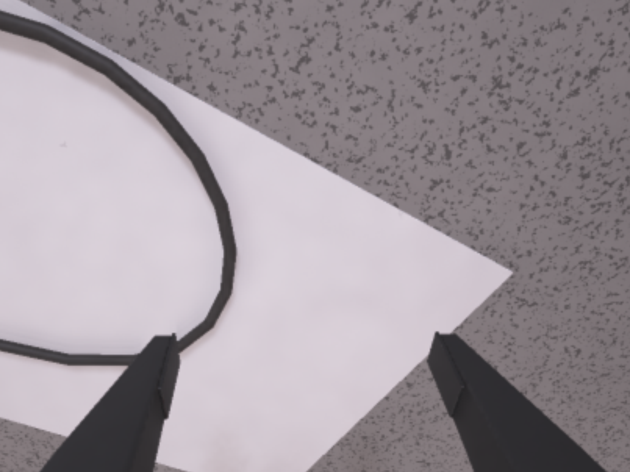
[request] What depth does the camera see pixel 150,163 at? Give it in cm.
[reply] 17 centimeters
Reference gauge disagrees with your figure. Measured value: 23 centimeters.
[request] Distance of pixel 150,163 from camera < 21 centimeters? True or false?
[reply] False
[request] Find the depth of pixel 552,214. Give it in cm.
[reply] 27 centimeters
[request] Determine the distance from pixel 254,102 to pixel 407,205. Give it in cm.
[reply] 10 centimeters
